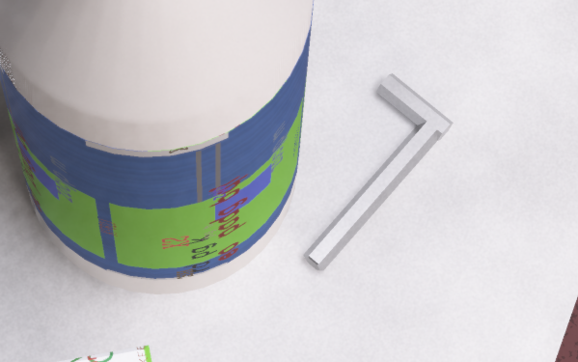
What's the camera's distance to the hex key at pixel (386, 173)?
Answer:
68.6 cm from the camera.
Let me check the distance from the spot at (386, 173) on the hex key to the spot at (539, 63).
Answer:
Around 5 cm, point to point.
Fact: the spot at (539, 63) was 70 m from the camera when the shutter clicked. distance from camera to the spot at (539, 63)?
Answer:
It looks closer to 70 cm, so I'd double-check that 70 m.
